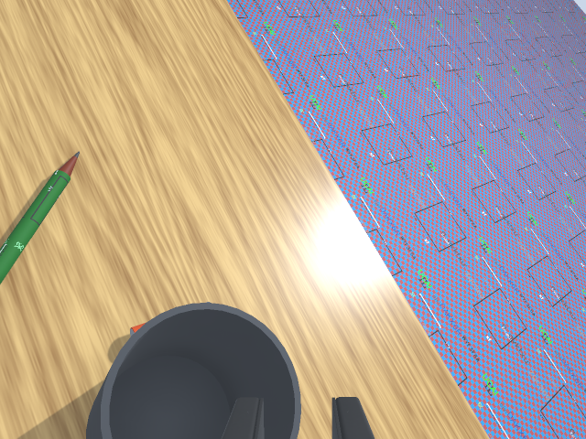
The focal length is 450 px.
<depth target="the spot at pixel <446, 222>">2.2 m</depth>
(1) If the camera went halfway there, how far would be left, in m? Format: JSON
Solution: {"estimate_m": 1.1}
